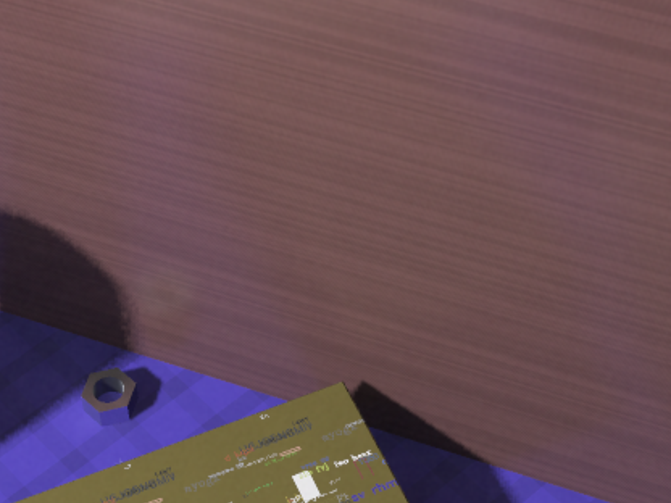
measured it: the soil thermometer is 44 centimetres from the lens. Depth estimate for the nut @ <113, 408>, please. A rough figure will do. Around 81 centimetres.
